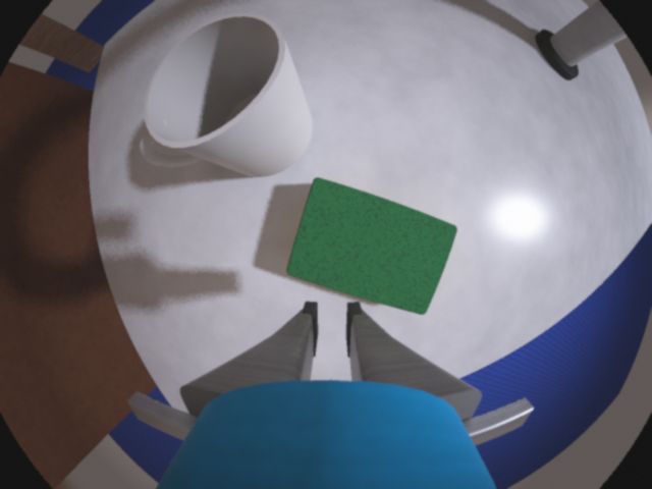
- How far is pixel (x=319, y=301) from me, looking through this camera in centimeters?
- ~20 centimetres
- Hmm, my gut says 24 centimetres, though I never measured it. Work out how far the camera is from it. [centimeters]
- ~20 centimetres
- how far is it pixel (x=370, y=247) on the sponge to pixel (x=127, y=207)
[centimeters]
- ~28.4 centimetres
